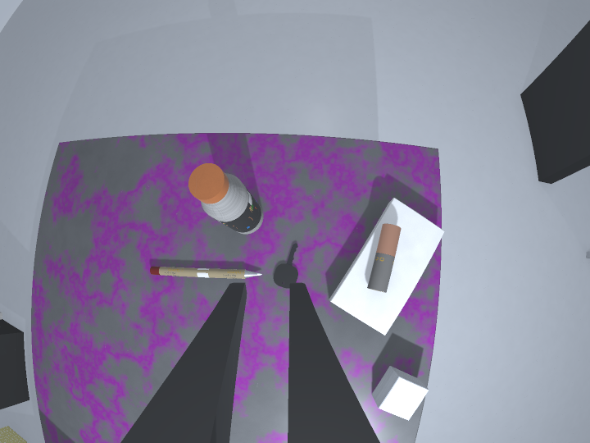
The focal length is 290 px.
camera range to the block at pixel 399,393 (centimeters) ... 26
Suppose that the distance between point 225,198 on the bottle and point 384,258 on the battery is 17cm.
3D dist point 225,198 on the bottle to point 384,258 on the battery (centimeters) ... 17
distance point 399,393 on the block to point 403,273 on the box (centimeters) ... 13.6
